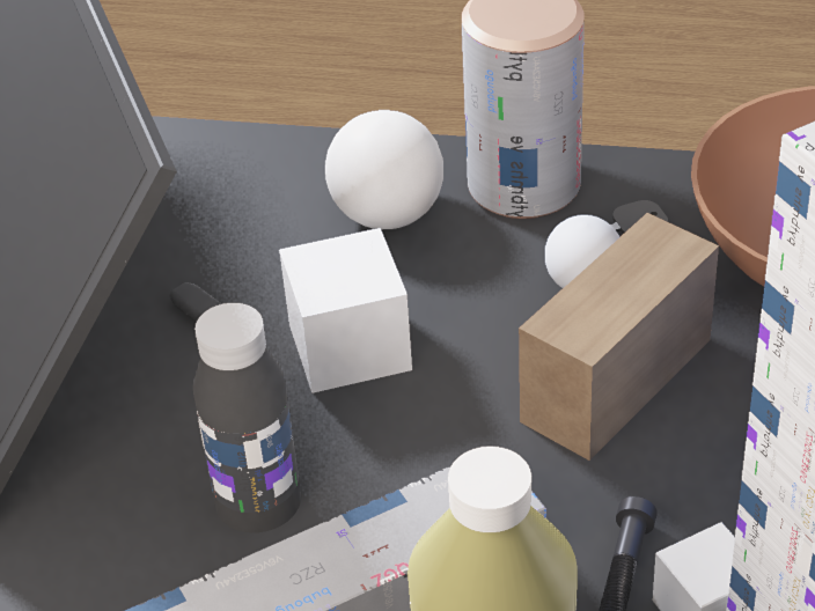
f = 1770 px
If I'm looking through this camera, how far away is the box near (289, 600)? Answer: roughly 77.3 centimeters
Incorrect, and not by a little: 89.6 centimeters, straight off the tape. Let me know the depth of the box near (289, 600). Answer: 89.6 centimeters
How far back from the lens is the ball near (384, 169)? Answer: roughly 111.9 centimeters
